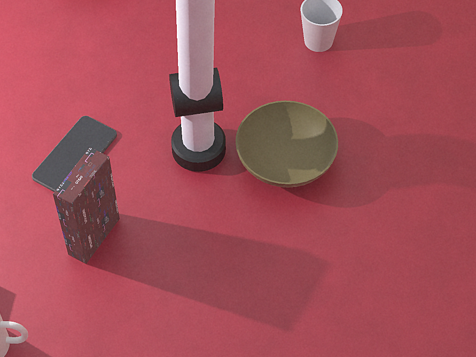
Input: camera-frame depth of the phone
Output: Roughly 1.87 m.
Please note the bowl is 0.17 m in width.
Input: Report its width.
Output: 0.17 m.
